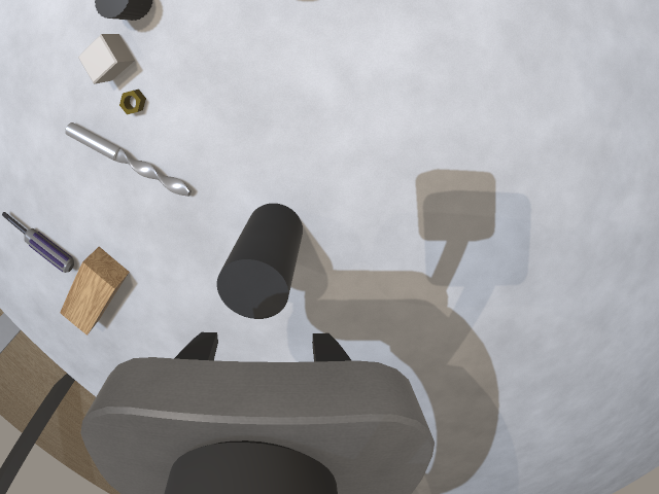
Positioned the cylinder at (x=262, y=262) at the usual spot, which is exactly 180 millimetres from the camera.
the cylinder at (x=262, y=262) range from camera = 180 millimetres
